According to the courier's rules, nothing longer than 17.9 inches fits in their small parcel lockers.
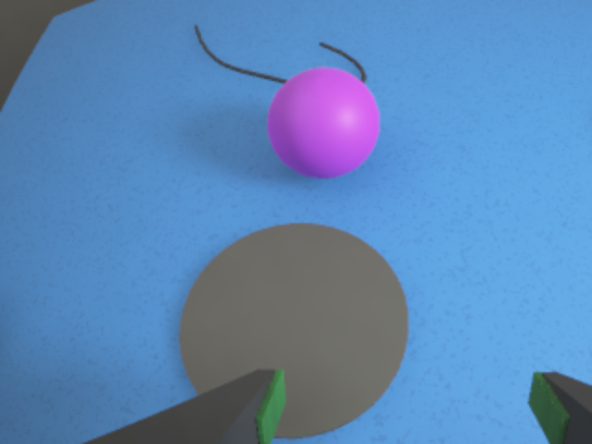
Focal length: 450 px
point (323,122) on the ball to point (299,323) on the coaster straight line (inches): 3.5
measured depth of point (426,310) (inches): 7.4
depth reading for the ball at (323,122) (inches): 7.8
